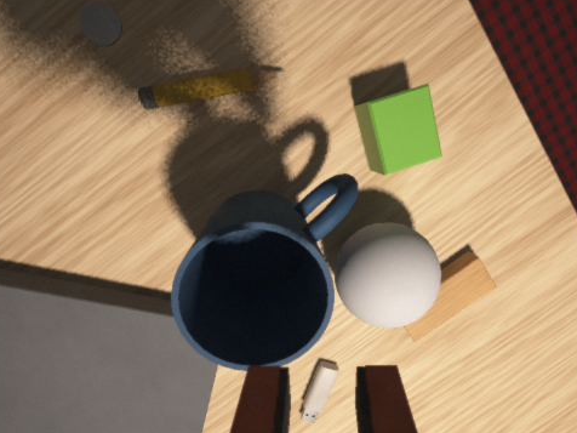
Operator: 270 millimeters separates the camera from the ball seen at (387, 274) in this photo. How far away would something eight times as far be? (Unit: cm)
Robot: 216
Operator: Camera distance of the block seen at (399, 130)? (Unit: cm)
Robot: 28.5
